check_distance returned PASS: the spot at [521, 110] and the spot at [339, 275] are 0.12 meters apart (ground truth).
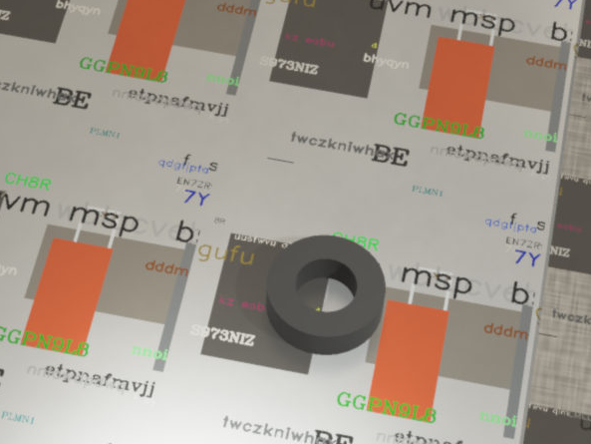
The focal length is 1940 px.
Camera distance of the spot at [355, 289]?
~0.779 meters.
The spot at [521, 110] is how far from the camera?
~0.841 meters.
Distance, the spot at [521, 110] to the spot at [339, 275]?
0.12 meters.
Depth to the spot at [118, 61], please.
~0.847 meters.
